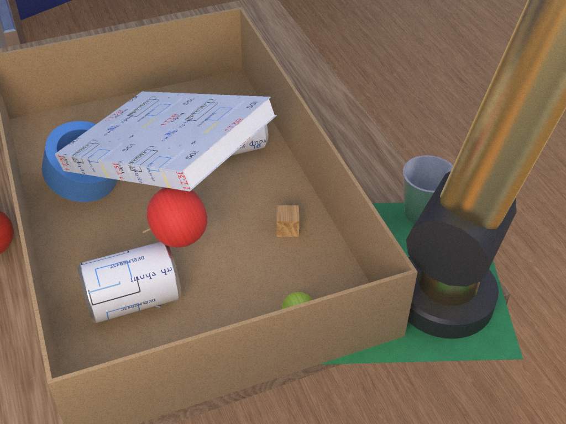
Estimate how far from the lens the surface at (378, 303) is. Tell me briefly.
It's about 845 millimetres away.
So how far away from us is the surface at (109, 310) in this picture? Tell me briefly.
I'd estimate 884 millimetres.
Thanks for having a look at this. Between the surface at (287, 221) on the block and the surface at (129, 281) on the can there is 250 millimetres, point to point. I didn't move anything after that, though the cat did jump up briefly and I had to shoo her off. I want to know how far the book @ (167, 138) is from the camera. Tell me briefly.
Depth: 996 millimetres.
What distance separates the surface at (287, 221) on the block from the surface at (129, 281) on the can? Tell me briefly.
No need to estimate: it's 250 millimetres.
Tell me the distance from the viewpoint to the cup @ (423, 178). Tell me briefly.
1133 millimetres.
